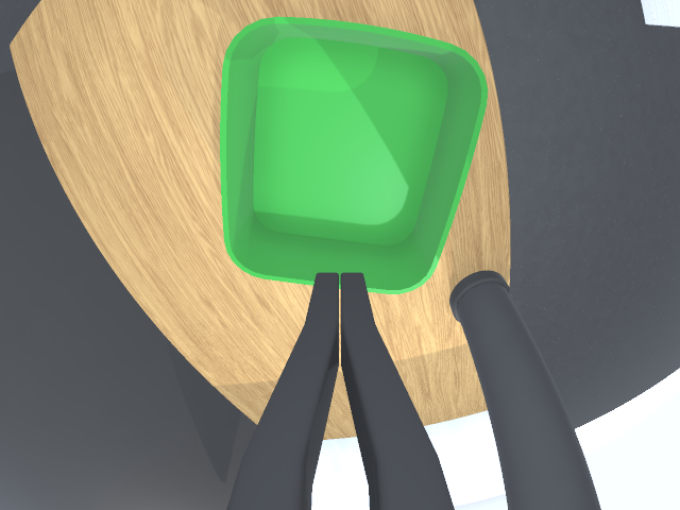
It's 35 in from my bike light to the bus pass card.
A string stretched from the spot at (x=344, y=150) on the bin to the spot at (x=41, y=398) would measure 22.2 in.
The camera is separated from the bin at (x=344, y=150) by 11.6 in.
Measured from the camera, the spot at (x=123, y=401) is 16.4 in away.
